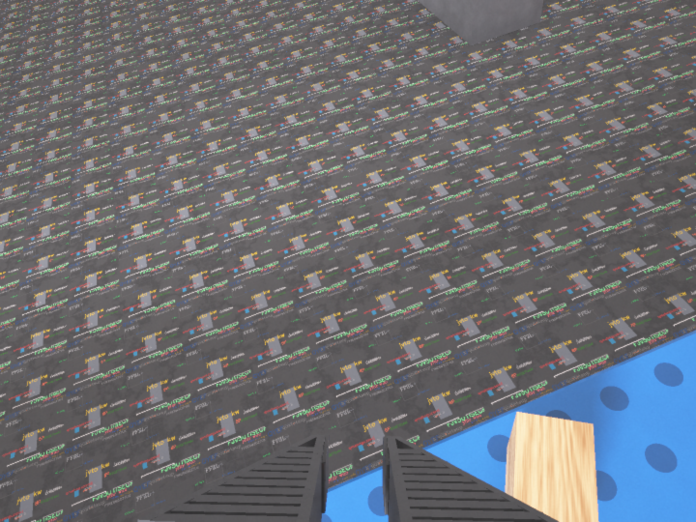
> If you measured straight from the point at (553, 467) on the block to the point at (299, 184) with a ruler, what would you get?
150.8 centimeters
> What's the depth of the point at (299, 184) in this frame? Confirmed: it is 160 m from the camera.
Roughly 163.8 centimeters. The 160 m figure must have the wrong number or unit.
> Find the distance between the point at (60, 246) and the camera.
161.9 centimeters
